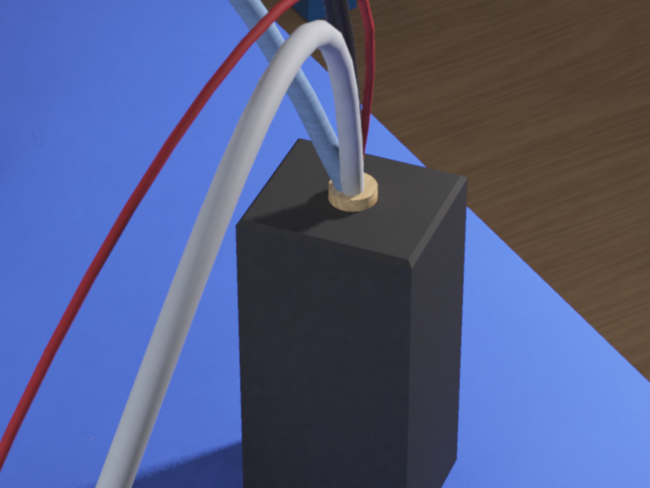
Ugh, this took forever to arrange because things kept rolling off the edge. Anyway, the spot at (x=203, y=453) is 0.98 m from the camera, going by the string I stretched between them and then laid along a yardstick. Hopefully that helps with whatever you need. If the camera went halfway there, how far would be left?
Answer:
0.49 m
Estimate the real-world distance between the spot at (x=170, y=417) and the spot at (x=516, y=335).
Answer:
0.144 m
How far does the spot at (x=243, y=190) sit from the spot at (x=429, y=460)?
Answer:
0.216 m
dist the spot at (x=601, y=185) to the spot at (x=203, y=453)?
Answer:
1.175 m
